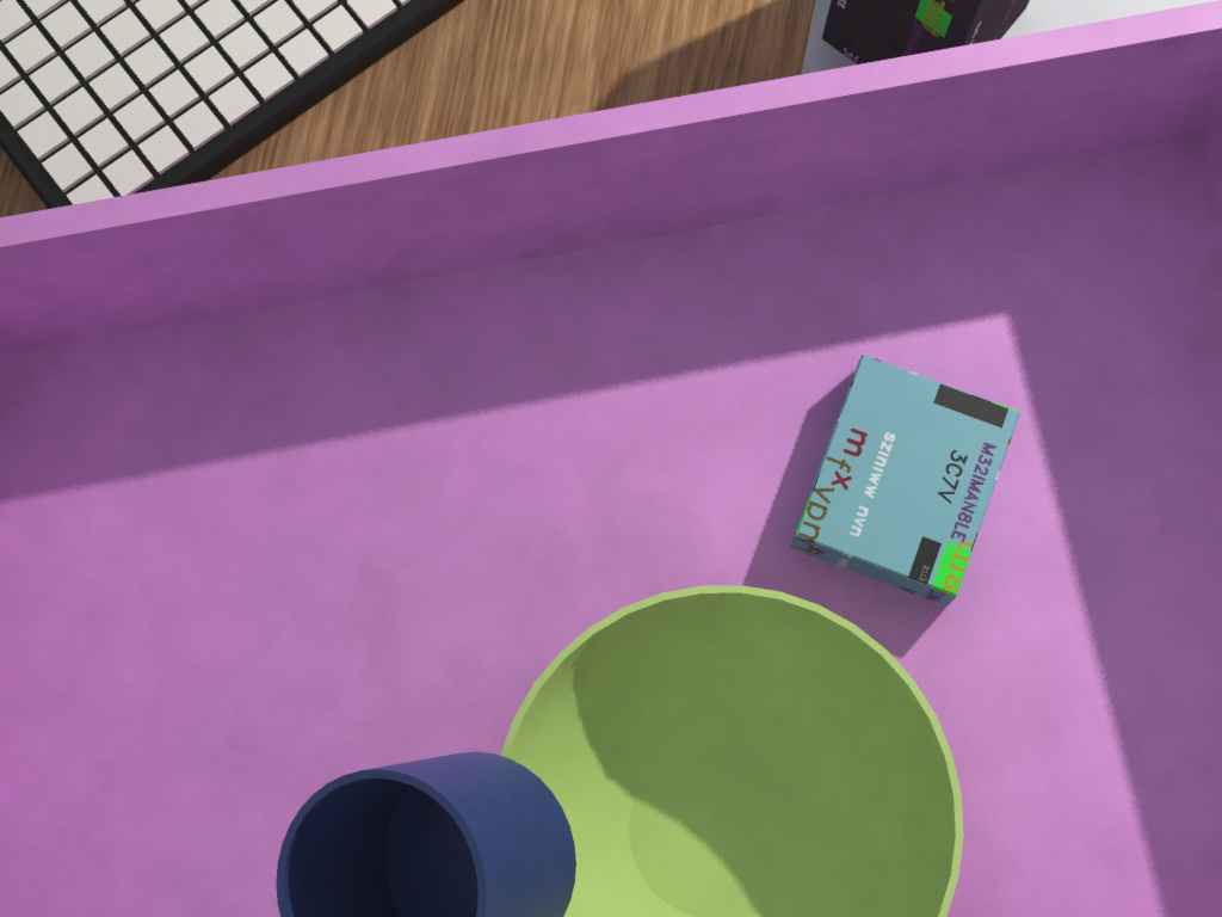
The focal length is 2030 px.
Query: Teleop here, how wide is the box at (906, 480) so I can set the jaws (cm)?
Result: 7.1
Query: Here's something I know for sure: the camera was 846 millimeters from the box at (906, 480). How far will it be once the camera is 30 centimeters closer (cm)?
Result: 54.6
